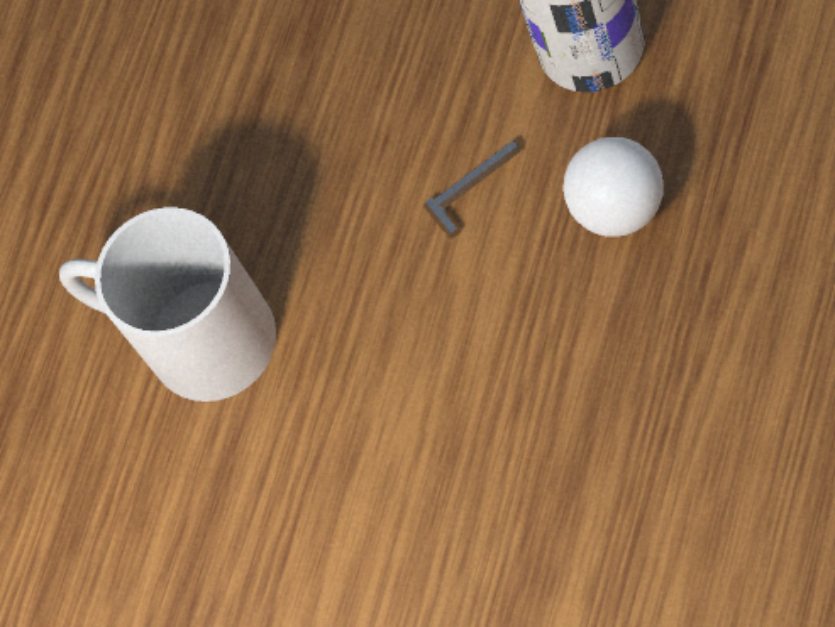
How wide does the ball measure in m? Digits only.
0.06
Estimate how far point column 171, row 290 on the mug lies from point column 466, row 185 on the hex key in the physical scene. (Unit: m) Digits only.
0.18
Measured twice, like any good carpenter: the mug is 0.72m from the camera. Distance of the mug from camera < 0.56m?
No.
